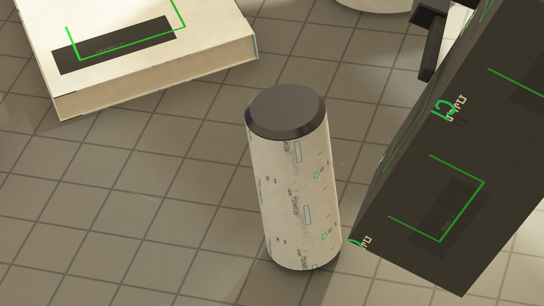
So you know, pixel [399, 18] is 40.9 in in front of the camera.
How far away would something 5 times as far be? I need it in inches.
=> Going by the figure you gave, it's 204.5 in.
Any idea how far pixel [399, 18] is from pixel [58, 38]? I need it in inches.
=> The 3D distance between pixel [399, 18] and pixel [58, 38] comes to 9.6 in.
